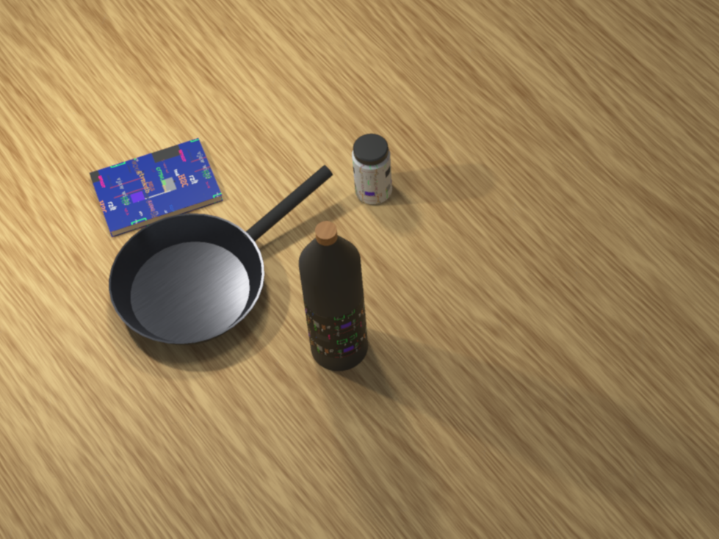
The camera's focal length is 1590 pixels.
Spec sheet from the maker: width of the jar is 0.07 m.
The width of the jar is 0.07 m.
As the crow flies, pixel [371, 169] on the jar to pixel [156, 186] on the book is 0.44 m.
